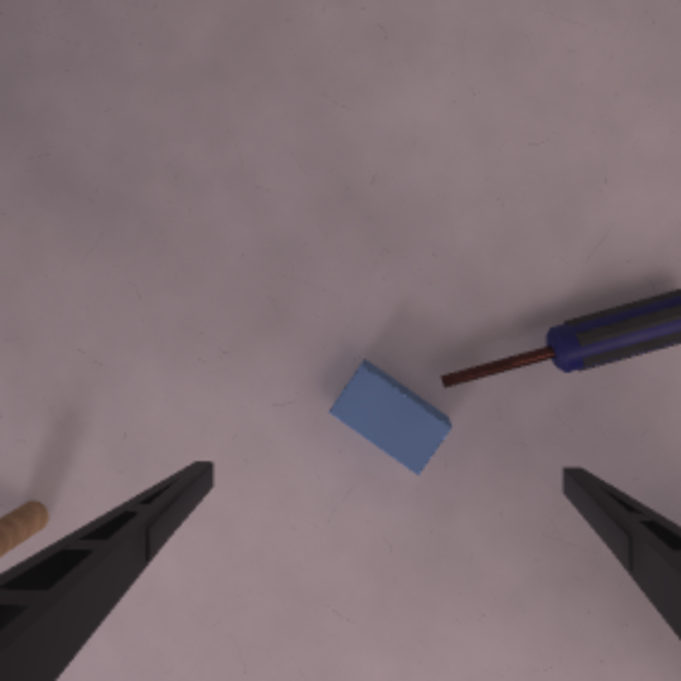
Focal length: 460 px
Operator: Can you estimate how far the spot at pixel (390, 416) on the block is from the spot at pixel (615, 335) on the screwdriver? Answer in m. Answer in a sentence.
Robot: The vector from the spot at pixel (615, 335) on the screwdriver to the spot at pixel (390, 416) on the block has a length of 0.115 metres.
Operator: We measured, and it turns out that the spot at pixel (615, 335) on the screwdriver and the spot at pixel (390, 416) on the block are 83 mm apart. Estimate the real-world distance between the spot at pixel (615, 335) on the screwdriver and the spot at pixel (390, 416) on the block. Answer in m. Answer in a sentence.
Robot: Measured in 3D, the distance from the spot at pixel (615, 335) on the screwdriver to the spot at pixel (390, 416) on the block is 0.083 metres.
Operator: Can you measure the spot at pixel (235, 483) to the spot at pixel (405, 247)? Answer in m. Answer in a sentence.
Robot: Taking depth into account, the spot at pixel (235, 483) and the spot at pixel (405, 247) are 0.116 metres apart.
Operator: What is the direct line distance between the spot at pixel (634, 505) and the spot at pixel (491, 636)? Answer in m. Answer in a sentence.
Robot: A straight line from the spot at pixel (634, 505) to the spot at pixel (491, 636) would be 0.143 metres long.
